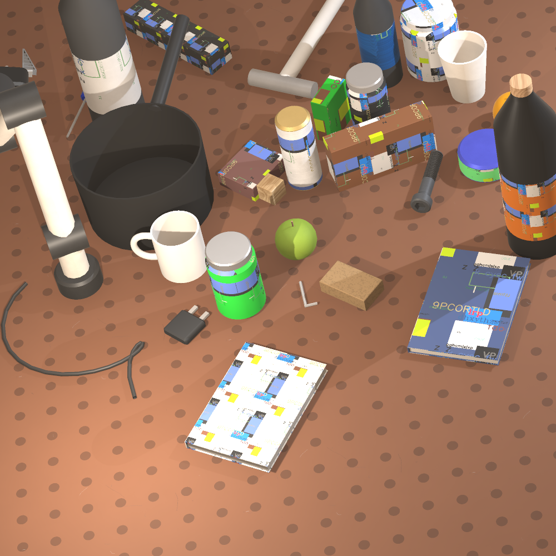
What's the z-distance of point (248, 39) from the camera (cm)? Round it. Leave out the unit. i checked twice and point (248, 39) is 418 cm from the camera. 418
